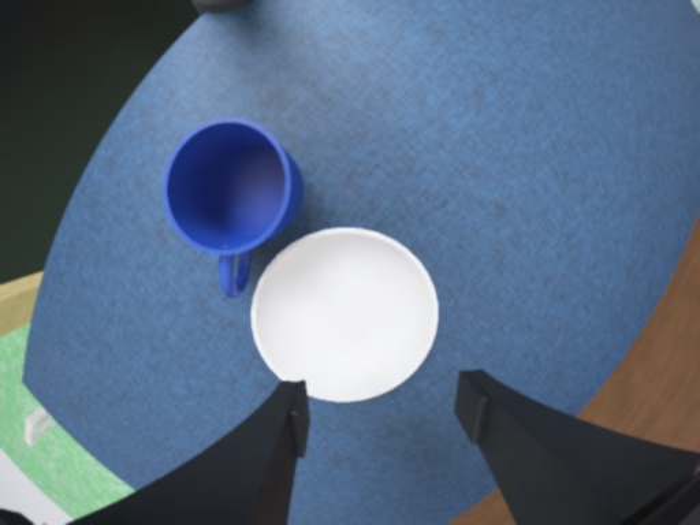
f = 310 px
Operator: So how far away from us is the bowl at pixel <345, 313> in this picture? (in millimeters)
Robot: 262 mm.
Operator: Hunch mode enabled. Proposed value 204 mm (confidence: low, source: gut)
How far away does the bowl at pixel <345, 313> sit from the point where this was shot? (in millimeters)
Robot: About 262 mm.
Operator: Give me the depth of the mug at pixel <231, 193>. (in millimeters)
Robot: 237 mm.
